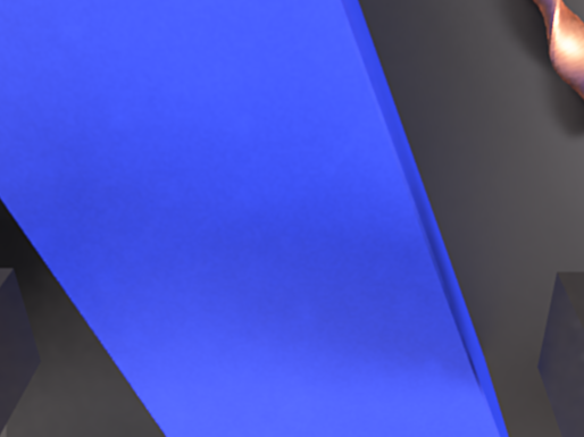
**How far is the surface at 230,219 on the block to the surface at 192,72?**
2.2 cm

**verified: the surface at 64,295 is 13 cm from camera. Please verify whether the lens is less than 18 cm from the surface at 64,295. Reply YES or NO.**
YES

